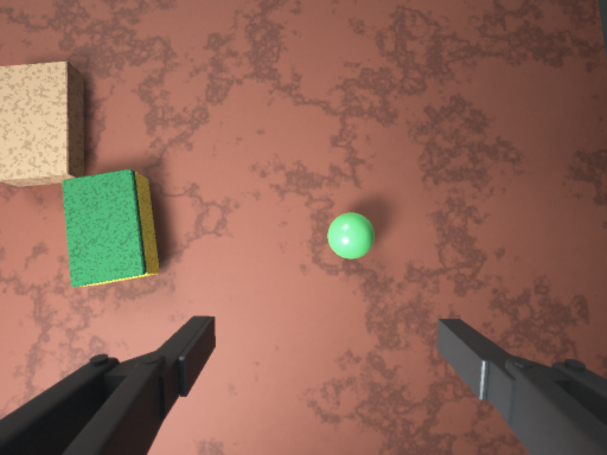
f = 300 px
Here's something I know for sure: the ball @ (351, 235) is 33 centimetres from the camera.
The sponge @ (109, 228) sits 34 centimetres from the camera.
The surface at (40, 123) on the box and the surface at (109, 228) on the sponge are 16 centimetres apart.
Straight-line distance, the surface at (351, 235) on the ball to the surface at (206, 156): 21 centimetres.
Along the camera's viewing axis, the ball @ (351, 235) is 33 centimetres out.
